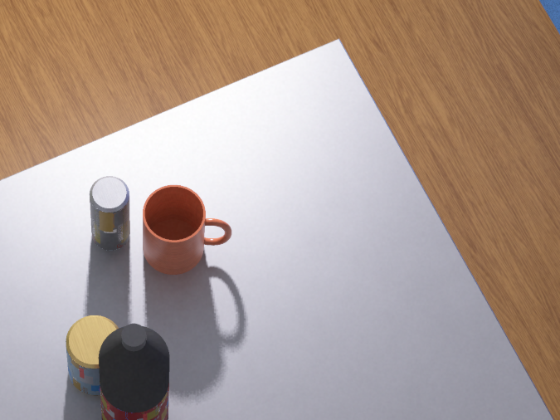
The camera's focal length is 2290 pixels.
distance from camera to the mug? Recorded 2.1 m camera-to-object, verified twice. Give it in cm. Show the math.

Distance from the camera = 210.0 cm (as stated)
There's nothing to calculate: the depth is 210.0 cm.
